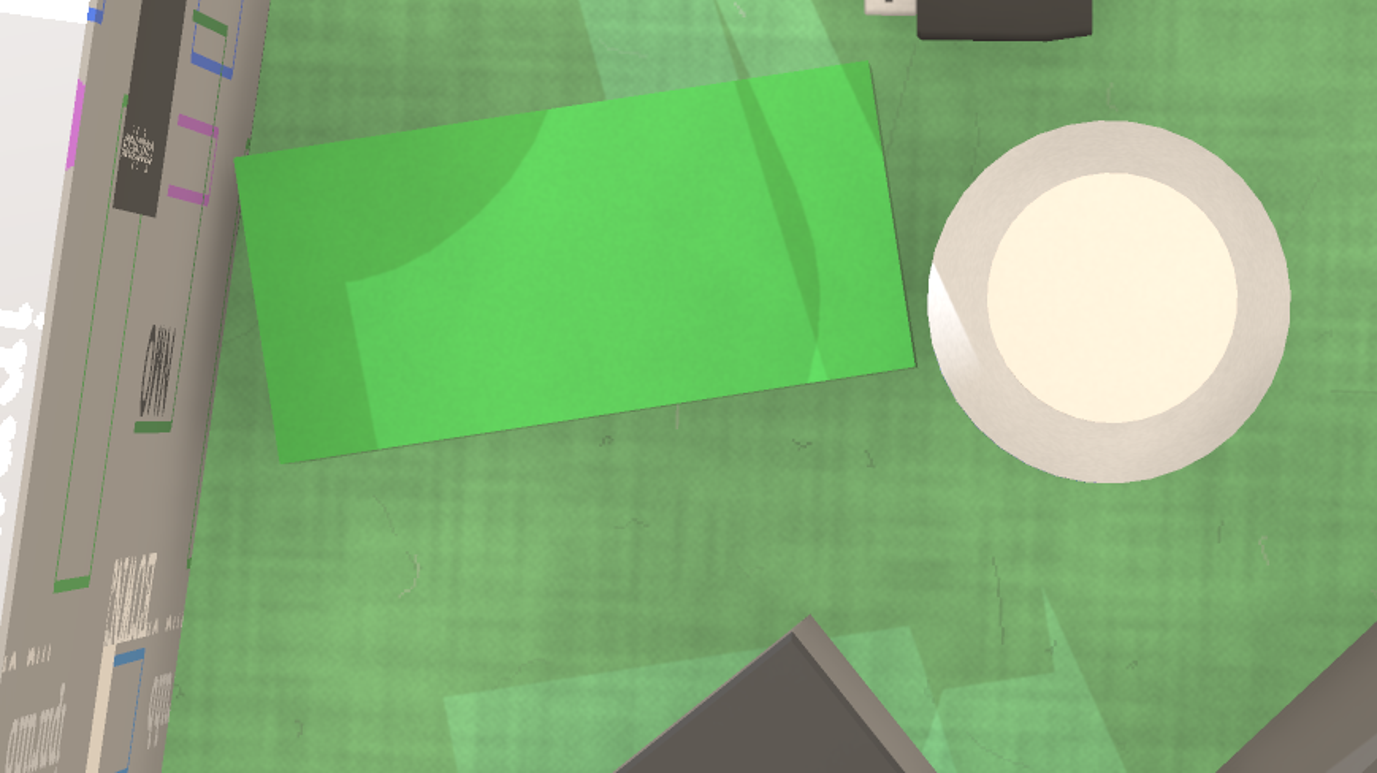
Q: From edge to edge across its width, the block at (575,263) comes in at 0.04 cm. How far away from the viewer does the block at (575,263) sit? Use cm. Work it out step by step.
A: 0.04 cm can't be right, so I'll go by the picture.
True span ≈ 4.0 cm
Edge pixels: (551, 110), (598, 415)
Span in pixels = √((598 - 551)² + (415 - 110)²) = 309 px
Focal length ≈ 8160 px
Distance = focal length · true span / span in pixels = 8160 · 4.0 / 309 = 105.6 cm
